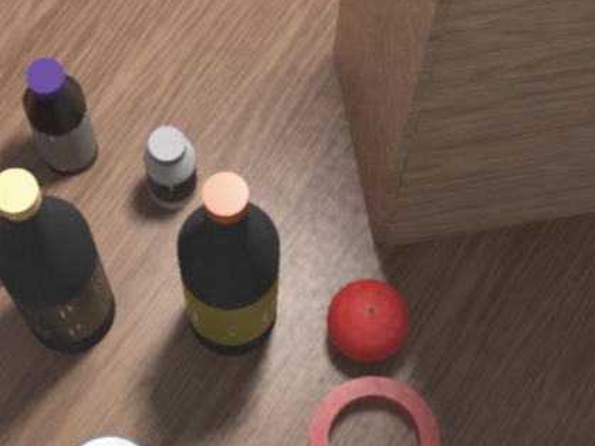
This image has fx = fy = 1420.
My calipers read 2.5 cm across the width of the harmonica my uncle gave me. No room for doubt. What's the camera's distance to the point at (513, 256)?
About 123.5 cm
